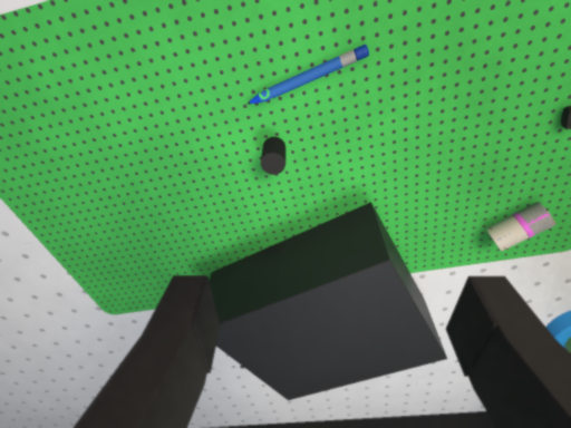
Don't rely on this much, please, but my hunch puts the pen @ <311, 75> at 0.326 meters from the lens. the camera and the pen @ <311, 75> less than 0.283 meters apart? Yep
